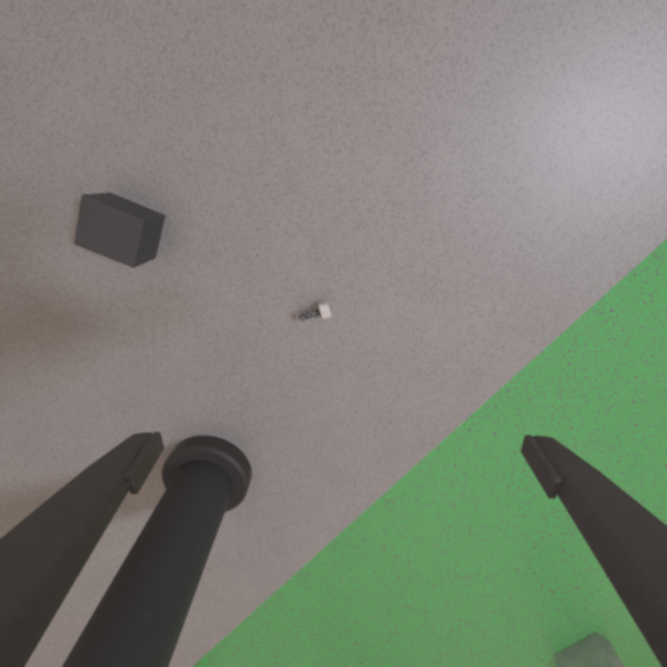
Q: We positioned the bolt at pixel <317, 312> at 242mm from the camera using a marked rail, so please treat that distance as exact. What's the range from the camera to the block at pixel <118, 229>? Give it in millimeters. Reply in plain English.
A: The camera is 208mm from the block at pixel <118, 229>.
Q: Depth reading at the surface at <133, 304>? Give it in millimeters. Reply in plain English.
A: The depth is 254mm.
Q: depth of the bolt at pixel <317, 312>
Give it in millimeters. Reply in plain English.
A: The answer is 242mm.
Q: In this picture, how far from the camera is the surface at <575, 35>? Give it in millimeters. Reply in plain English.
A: That's 190mm.
